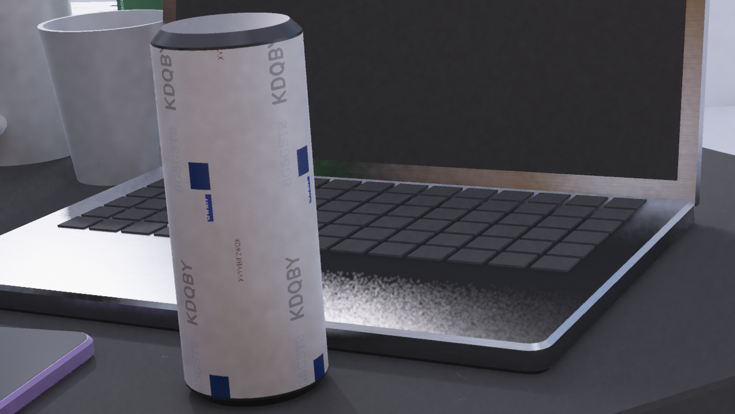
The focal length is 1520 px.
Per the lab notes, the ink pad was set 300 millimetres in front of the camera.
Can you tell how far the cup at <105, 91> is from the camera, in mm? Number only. 848
